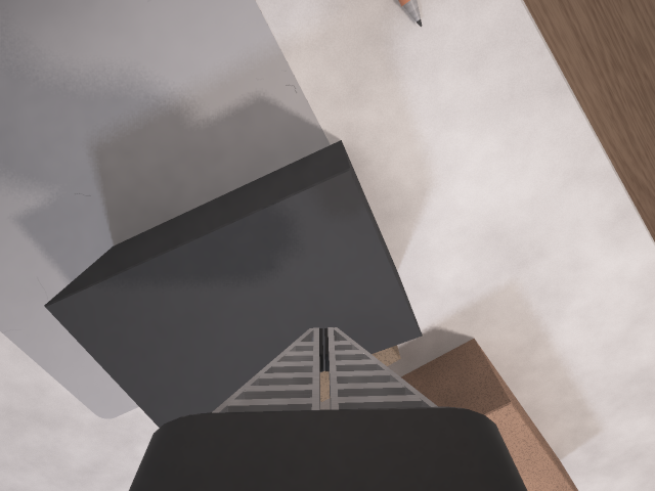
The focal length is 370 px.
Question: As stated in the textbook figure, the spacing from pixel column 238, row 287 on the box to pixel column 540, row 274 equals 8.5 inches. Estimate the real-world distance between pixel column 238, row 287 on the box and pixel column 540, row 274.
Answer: 8.5 inches

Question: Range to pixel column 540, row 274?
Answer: 10.7 inches

